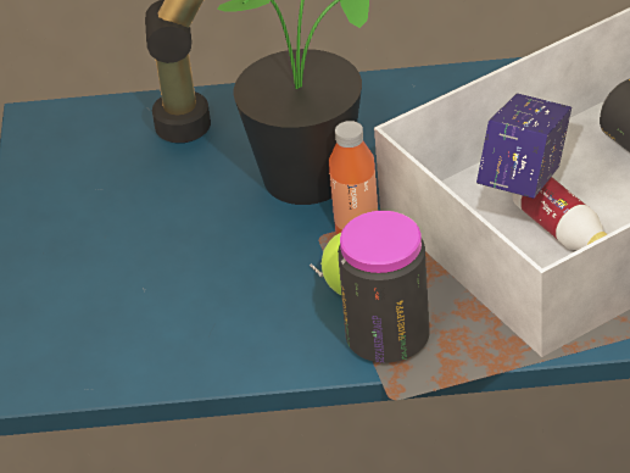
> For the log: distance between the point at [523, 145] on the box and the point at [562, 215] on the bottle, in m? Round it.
About 0.1 metres
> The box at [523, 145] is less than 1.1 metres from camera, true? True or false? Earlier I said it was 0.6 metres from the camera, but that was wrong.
False
